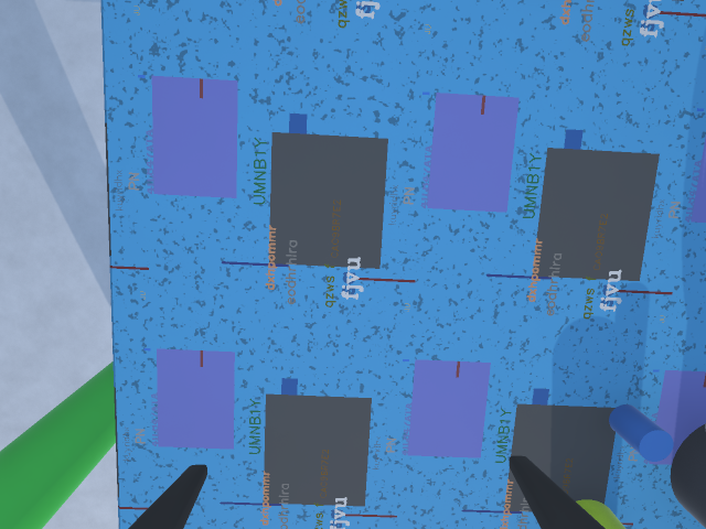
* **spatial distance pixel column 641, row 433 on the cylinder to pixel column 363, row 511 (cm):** 16.9
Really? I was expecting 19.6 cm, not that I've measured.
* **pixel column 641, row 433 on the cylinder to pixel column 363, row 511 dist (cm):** 16.9
